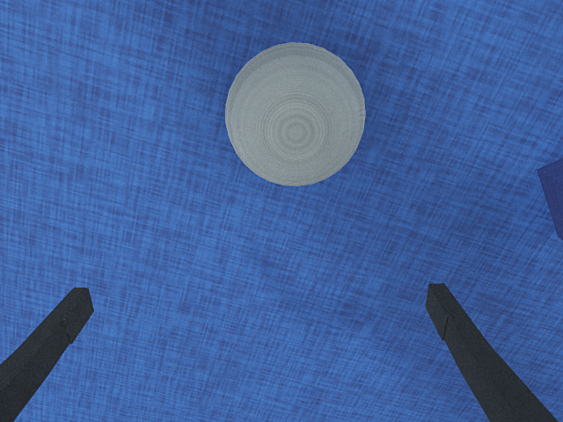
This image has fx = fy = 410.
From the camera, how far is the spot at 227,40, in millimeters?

The camera is 215 mm from the spot at 227,40.

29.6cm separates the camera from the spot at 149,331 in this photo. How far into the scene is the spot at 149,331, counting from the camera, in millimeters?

Depth: 296 mm.

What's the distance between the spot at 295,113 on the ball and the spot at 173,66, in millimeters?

It comes to 93 mm.

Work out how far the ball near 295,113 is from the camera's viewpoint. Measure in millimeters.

The camera is 165 mm from the ball near 295,113.

